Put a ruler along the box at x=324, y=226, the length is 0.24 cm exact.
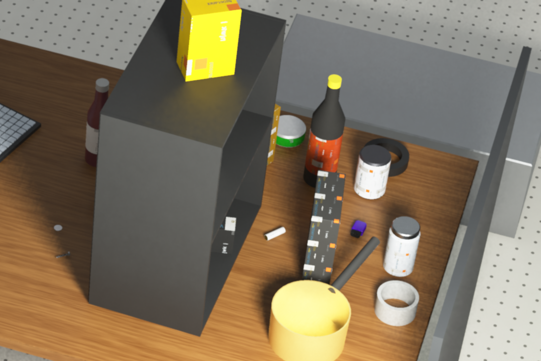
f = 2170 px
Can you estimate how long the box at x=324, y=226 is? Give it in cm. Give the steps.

0.24 cm can't be right, so I'll go by the picture.
Distance from the camera ≈ 476.3 cm
Endpoints: (315, 280), (332, 172)
Size in the image = √((332 - 315)² + (280 - 172)²) = 109 px
True size = distance from the camera · size in the image / focal length = 476.3 · 109 / 2170 = 23.9 cm
